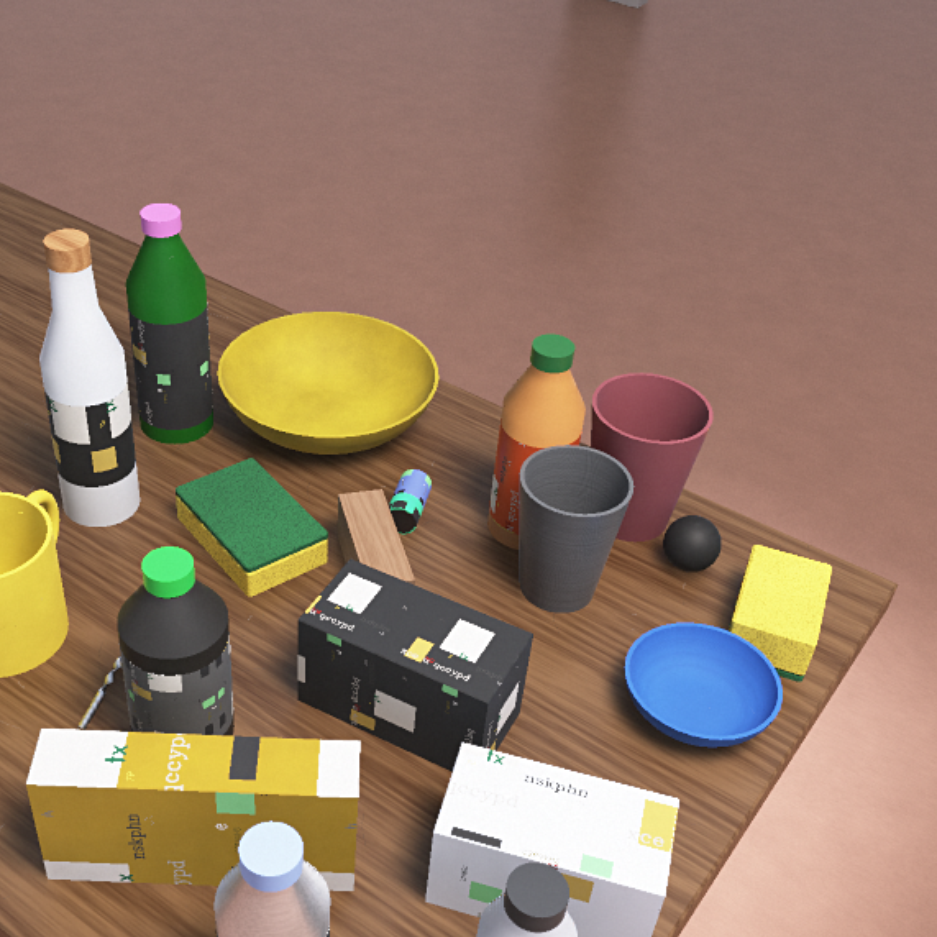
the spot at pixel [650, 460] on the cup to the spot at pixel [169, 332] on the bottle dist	15 inches.
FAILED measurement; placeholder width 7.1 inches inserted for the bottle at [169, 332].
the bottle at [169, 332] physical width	2.4 inches.
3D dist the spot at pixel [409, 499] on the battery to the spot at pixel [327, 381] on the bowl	7.8 inches.
